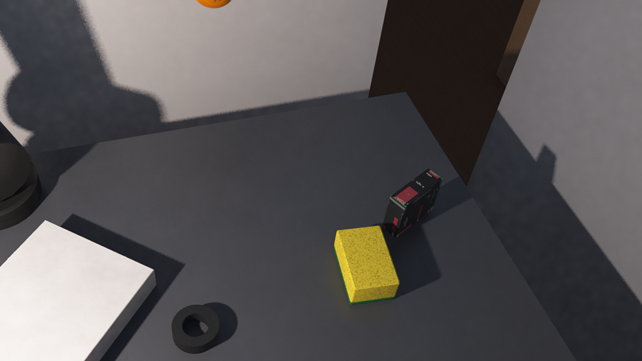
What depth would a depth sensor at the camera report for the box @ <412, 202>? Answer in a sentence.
I'd estimate 0.918 metres.
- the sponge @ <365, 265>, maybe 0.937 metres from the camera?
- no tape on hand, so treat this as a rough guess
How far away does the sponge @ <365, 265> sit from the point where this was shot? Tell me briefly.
Roughly 0.877 metres.
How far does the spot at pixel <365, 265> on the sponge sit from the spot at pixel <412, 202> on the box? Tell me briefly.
Around 0.111 metres, point to point.
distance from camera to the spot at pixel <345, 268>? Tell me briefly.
0.883 metres.
